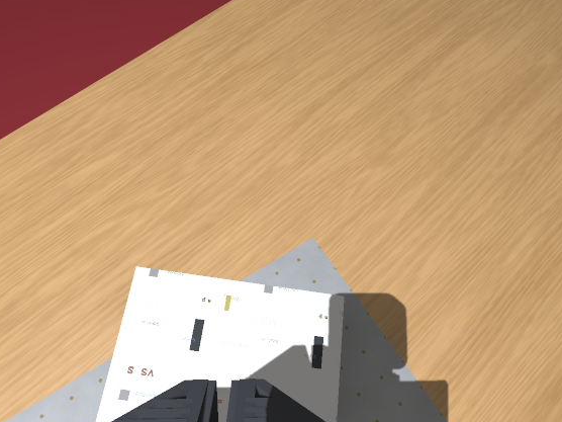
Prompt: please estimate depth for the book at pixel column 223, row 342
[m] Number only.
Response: 0.342

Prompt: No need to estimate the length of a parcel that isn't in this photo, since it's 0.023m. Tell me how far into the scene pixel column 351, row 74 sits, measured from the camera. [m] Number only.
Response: 0.494

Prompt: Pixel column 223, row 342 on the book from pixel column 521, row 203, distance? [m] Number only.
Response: 0.303

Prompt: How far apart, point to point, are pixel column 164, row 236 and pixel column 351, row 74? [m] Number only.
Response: 0.258

